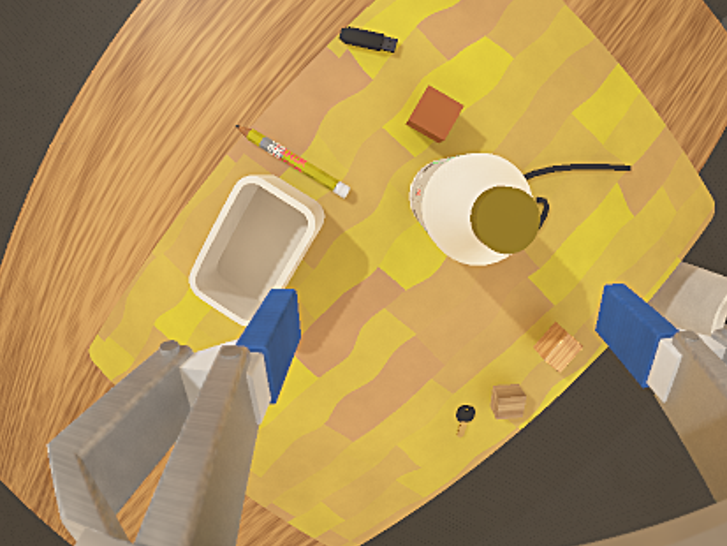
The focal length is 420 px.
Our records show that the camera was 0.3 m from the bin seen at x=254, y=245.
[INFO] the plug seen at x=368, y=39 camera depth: 0.256 m
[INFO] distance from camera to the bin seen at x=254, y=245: 0.3 m
